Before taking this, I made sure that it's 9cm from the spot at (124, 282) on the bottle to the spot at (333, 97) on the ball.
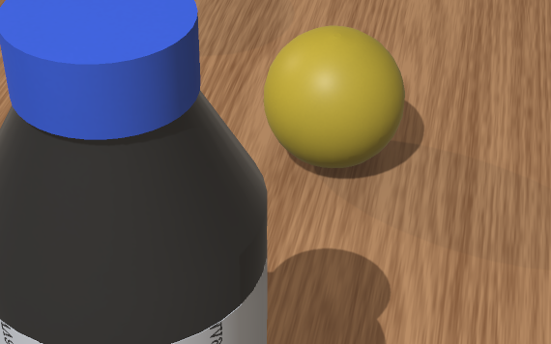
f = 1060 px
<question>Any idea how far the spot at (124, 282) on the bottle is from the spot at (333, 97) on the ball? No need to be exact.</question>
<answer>9cm</answer>
